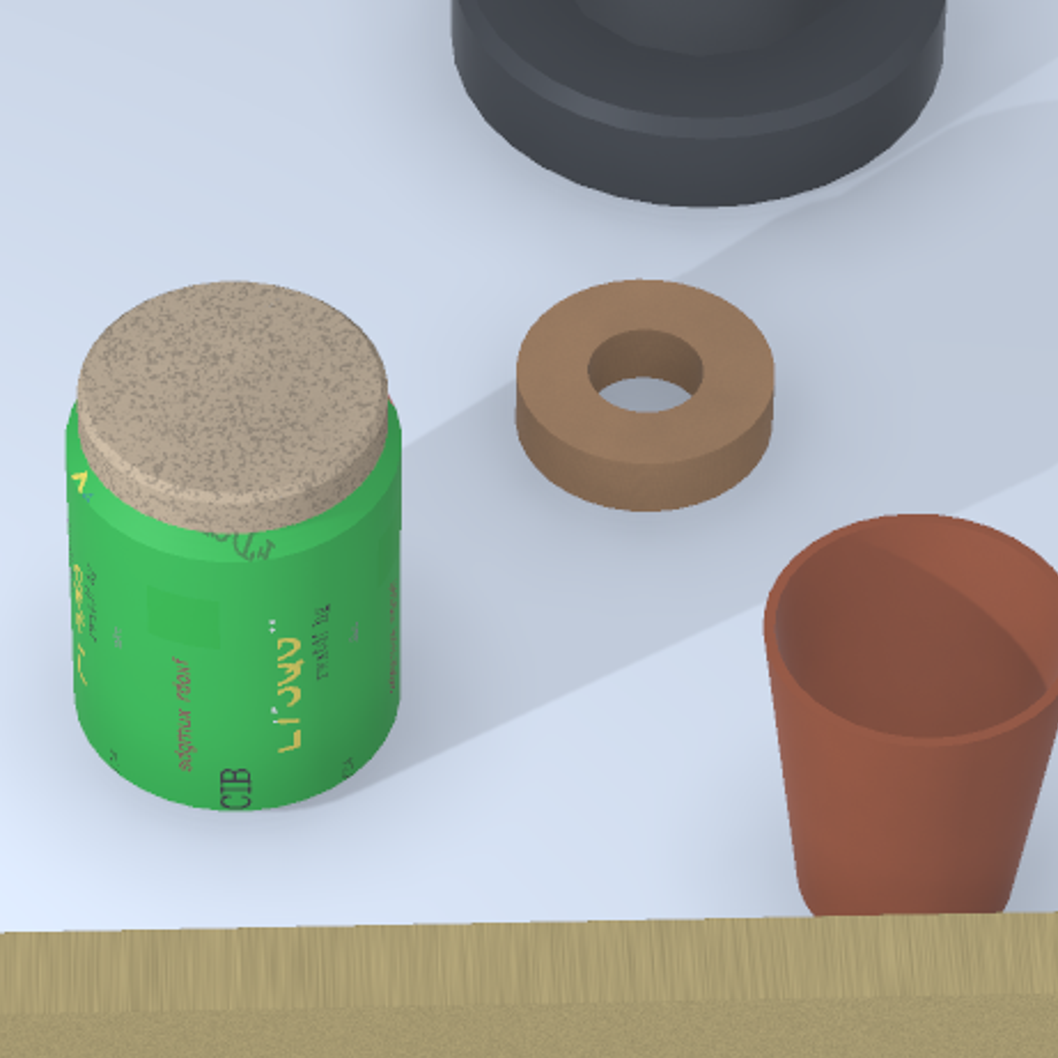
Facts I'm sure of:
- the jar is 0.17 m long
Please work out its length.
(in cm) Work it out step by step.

Actual span ≈ 17.0 cm (from the question)
Answer: 17.0 cm
